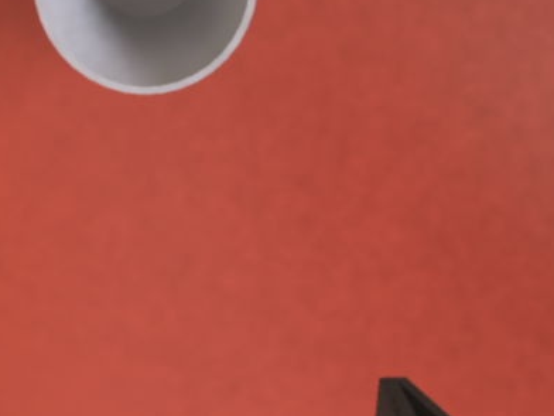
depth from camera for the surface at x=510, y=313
52 centimetres
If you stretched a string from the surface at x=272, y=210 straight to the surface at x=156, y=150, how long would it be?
7.1 centimetres
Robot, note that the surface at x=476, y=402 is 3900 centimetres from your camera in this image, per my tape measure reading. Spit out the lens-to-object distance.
I think there's been a mix-up: it looks like 54.3 centimetres, not 3900 centimetres.
